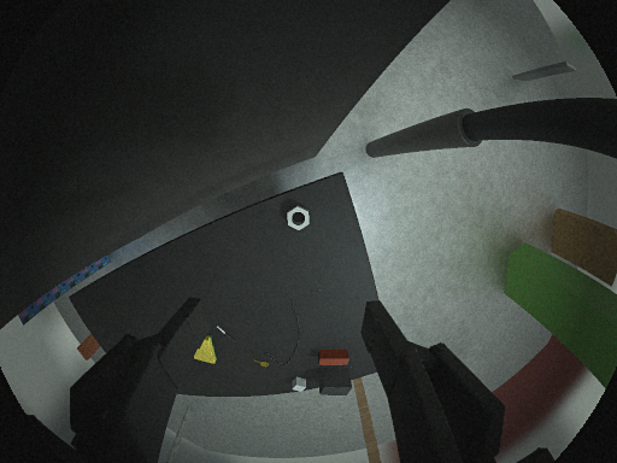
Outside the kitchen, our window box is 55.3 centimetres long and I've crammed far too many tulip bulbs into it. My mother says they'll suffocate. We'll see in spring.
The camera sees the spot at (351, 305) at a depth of 45.7 centimetres.
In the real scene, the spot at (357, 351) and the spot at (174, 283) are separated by 51.7 centimetres, point to point.
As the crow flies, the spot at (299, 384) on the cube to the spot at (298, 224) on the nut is 48.7 centimetres.
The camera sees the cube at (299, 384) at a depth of 51.3 centimetres.
